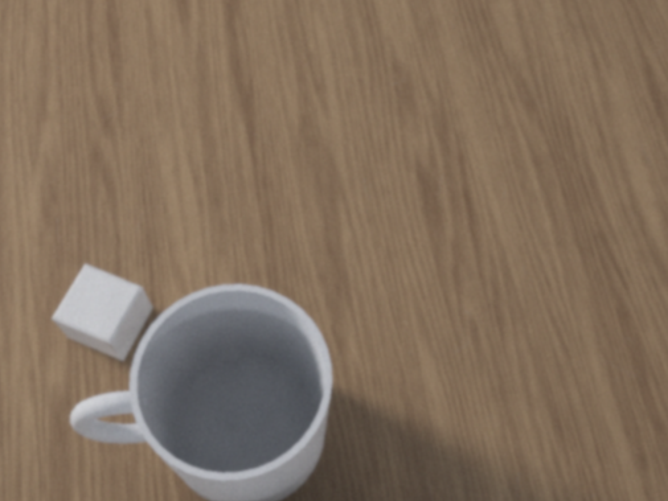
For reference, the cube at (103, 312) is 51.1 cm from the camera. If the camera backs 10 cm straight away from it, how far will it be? 61.1 cm
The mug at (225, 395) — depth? 52.9 cm
